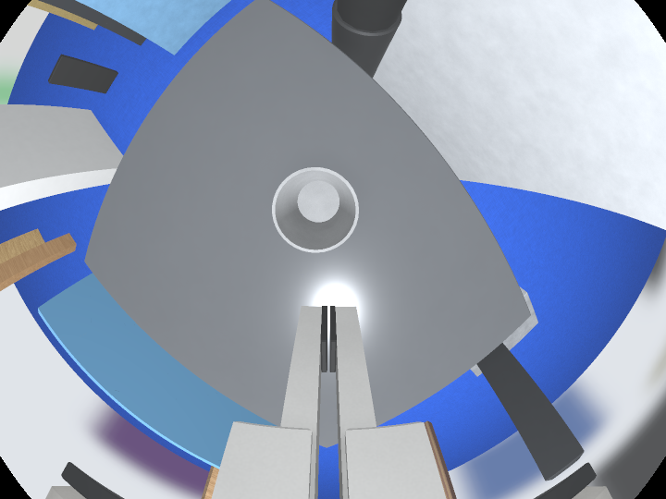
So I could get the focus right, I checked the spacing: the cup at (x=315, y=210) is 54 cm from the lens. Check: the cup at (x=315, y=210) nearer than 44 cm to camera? No
